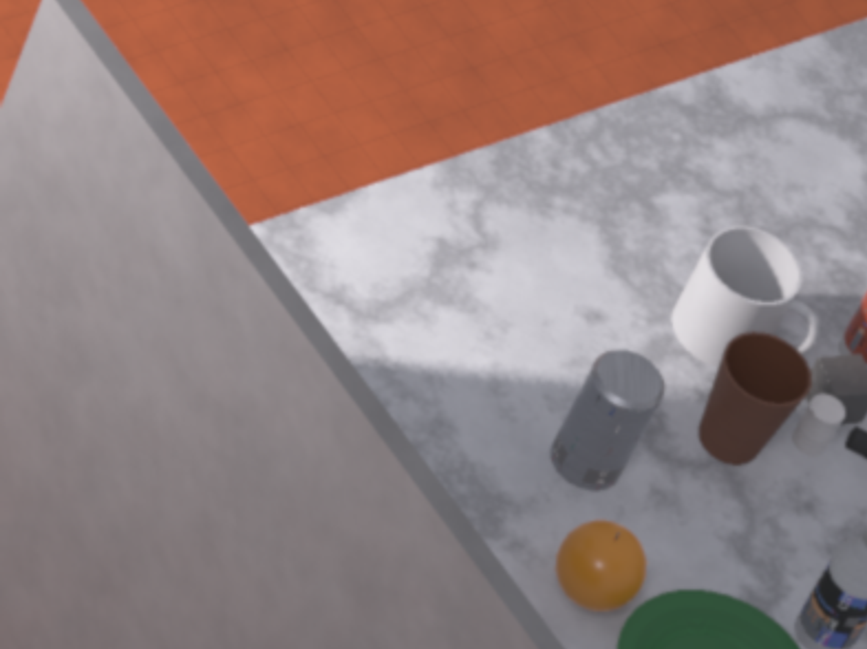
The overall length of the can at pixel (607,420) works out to 0.13 meters.
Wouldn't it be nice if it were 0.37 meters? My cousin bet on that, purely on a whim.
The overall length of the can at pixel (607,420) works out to 0.13 meters.
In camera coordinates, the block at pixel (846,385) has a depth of 5.21 meters.
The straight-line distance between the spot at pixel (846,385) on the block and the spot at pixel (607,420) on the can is 0.29 meters.
